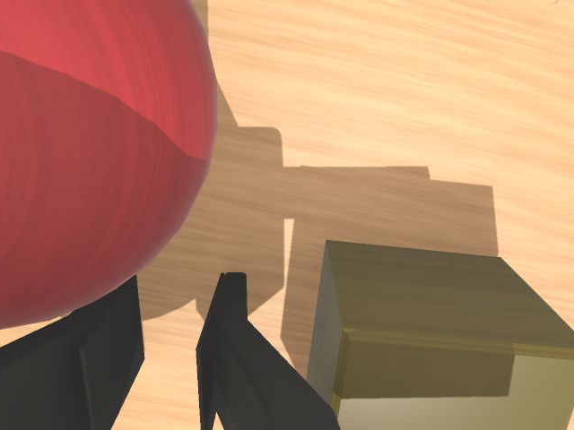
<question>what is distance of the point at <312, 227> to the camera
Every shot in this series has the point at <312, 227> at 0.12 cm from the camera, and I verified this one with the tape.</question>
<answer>It looks closer to 0.12 m, so I'd double-check that 0.12 cm.</answer>
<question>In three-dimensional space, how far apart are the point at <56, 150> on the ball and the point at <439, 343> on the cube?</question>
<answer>0.062 m</answer>
